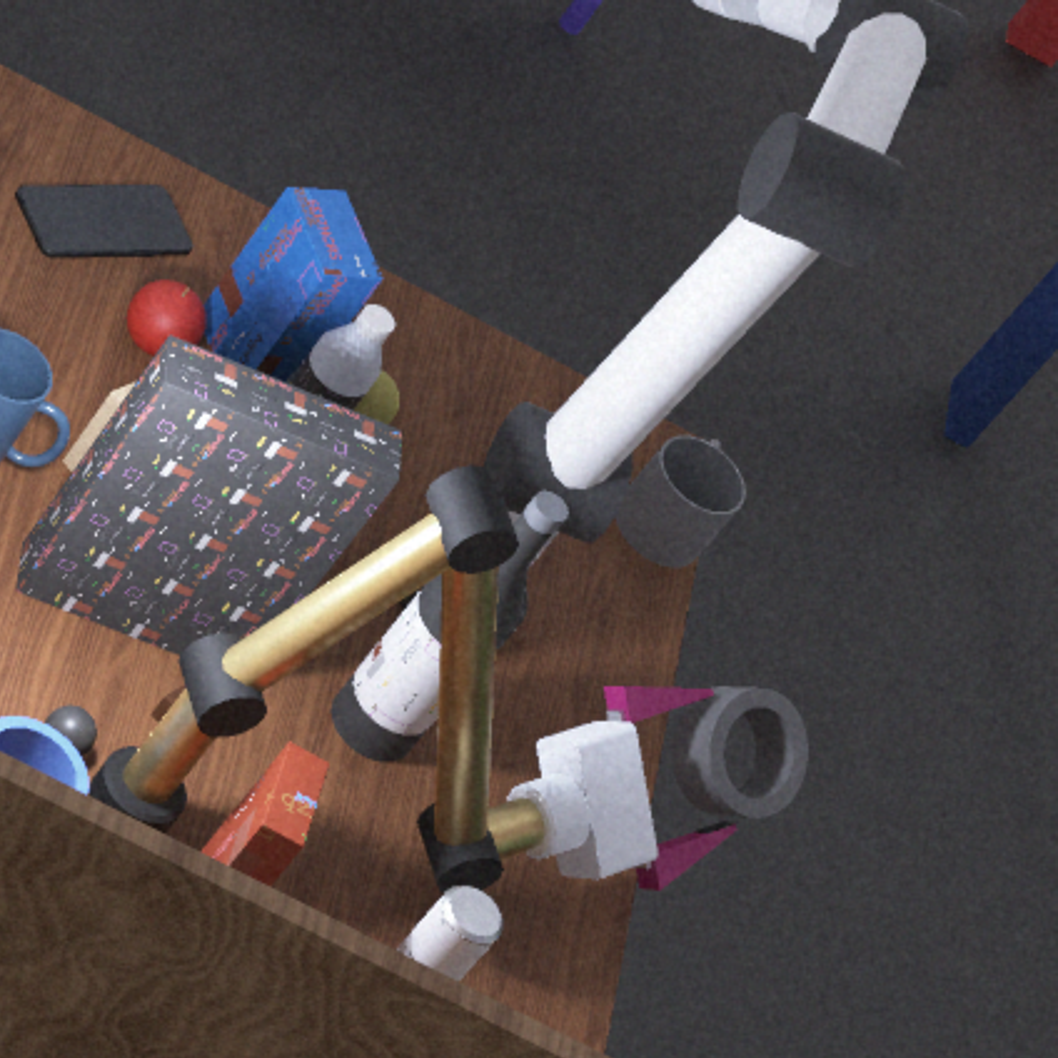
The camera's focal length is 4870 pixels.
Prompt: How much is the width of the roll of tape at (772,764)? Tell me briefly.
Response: About 0.12 metres across.

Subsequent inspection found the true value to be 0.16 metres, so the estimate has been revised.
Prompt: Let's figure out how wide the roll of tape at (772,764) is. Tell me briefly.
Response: 0.16 metres

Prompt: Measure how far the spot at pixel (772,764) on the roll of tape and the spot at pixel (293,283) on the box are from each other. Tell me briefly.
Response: Straight line: 0.78 metres.

